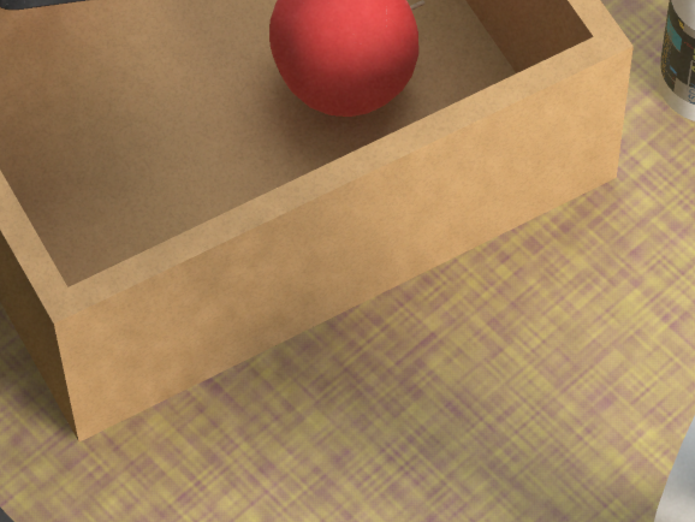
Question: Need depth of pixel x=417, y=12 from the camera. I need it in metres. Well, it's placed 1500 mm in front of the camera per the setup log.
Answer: 1.5 meters

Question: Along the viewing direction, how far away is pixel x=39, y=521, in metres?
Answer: 1.37 meters

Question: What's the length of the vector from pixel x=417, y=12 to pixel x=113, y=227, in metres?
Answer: 0.2 meters

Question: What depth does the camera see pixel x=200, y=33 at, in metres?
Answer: 1.5 meters

